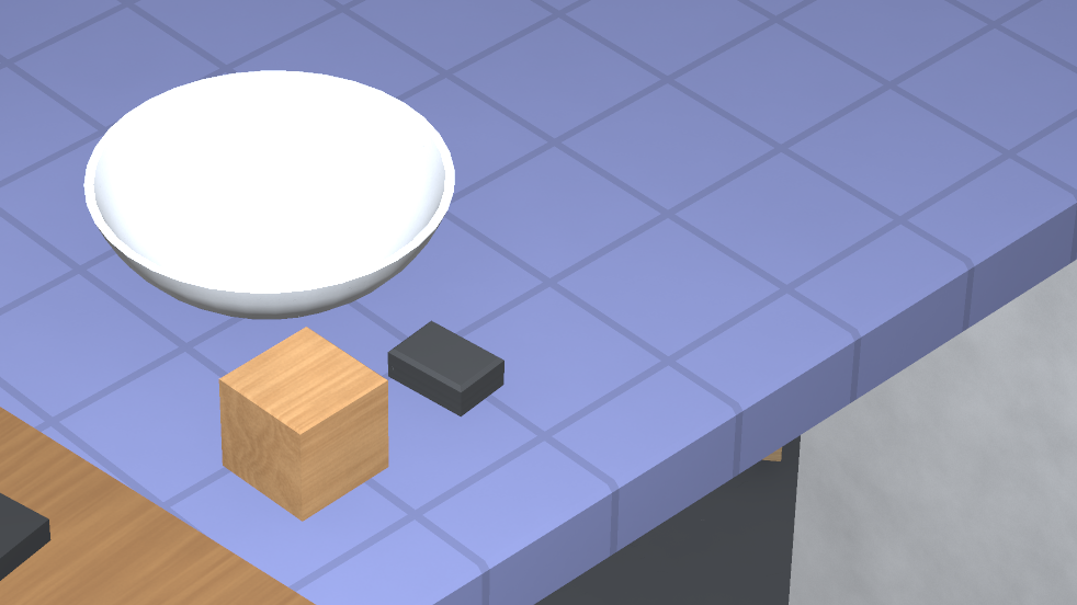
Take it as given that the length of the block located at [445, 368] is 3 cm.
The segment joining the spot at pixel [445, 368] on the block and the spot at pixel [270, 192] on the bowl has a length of 11 cm.
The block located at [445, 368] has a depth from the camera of 118 cm.
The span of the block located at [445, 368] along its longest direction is 3 cm.
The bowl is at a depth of 126 cm.
